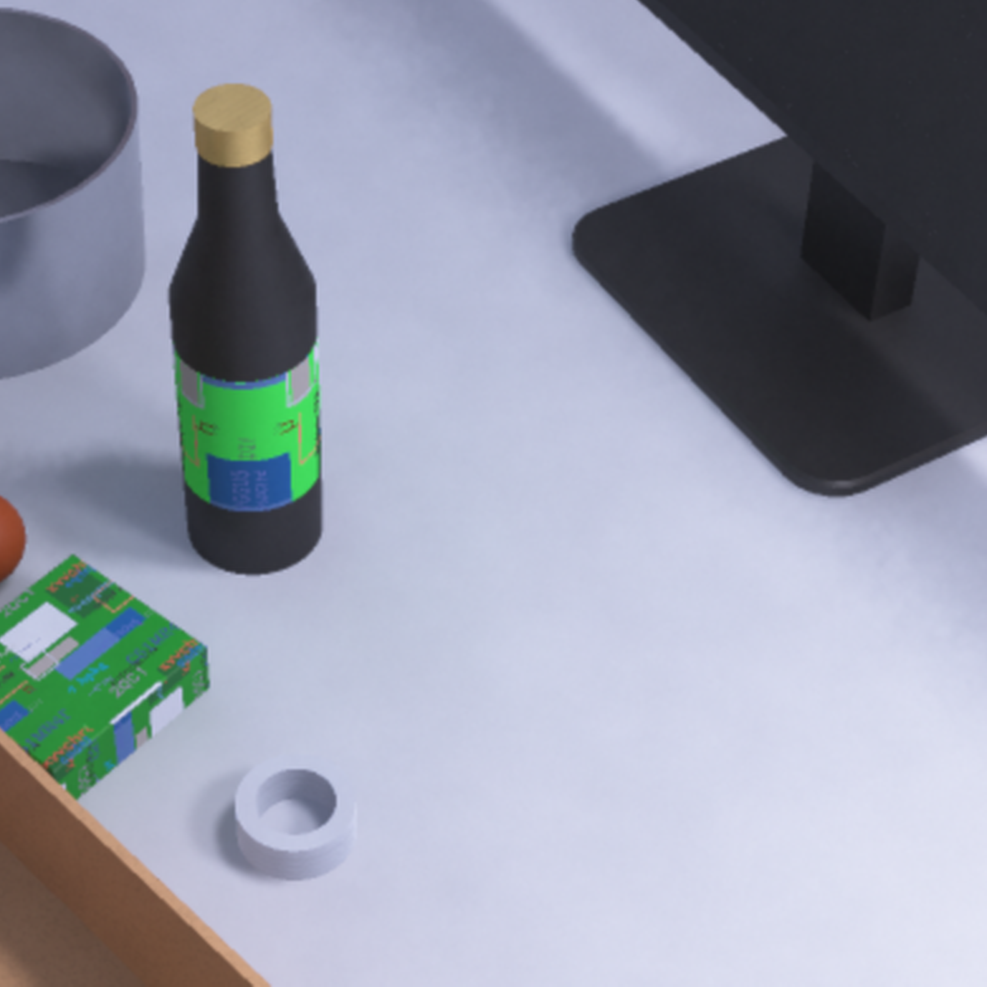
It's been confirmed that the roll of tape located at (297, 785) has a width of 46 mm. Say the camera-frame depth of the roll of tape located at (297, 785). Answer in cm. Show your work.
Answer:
Actual size ≈ 4.6 cm (as stated)
Opposite edges: (236, 817), (355, 817)
Apparent size = 355 − 236 = 119 px
Focal length ≈ 2590 px
Distance = focal length × actual size / apparent size = 2590 × 4.6 / 119 = 100.1 cm
